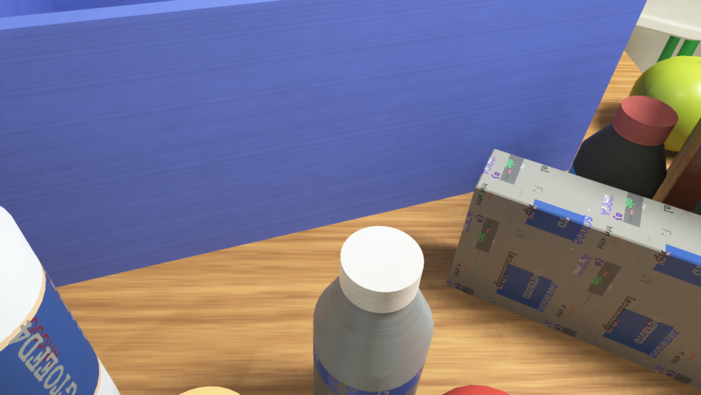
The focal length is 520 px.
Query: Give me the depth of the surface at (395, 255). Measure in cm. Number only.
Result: 18.6
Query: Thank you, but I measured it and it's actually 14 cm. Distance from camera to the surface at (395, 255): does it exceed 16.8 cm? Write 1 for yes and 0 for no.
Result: 0
